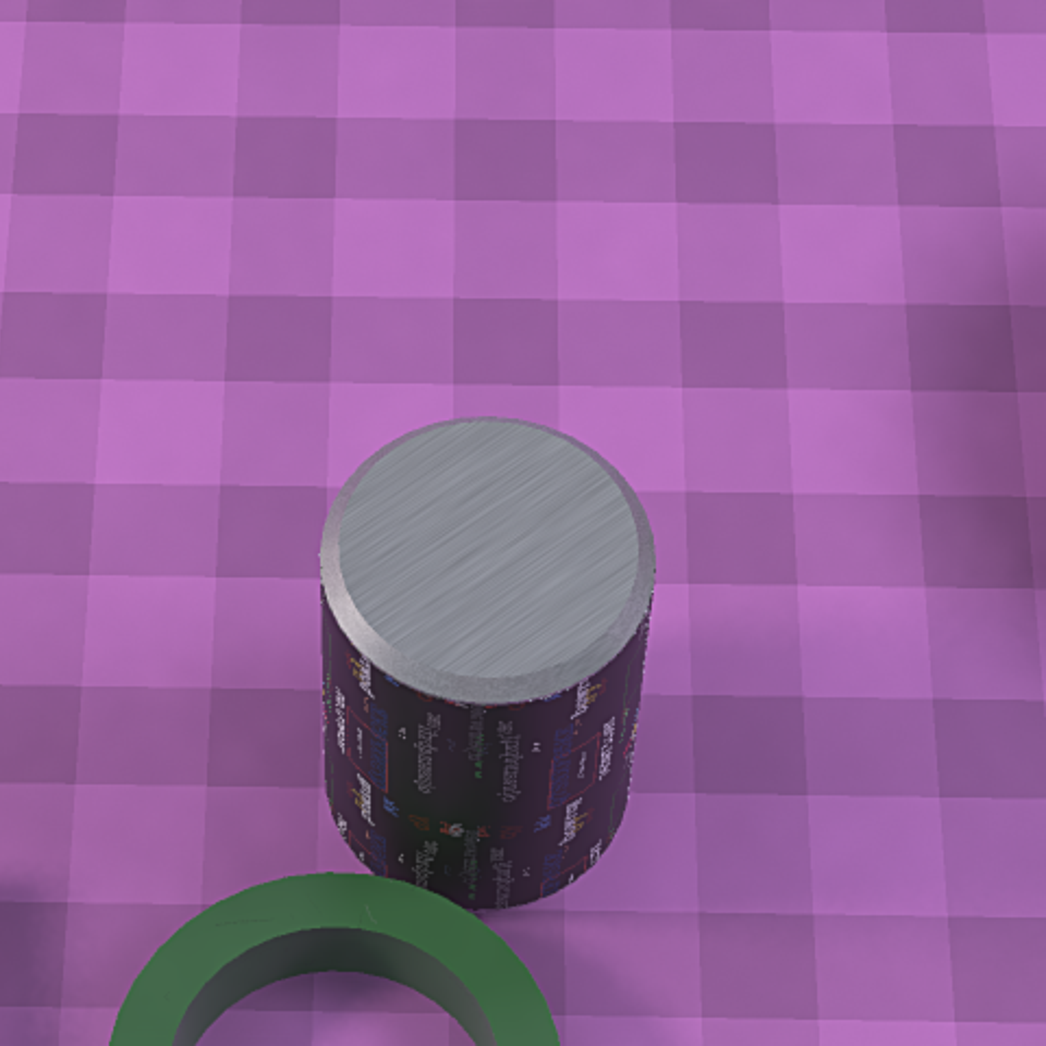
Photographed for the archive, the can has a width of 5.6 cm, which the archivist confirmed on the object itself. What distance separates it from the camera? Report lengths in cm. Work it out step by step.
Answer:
Real size ≈ 5.6 cm (given)
Edge pixels: (323, 663), (643, 663)
Size in pixels = 643 − 323 = 320 px
Focal length ≈ 3830 px
Depth = focal length × real size / size in pixels = 3830 × 5.6 / 320 = 67.0 cm
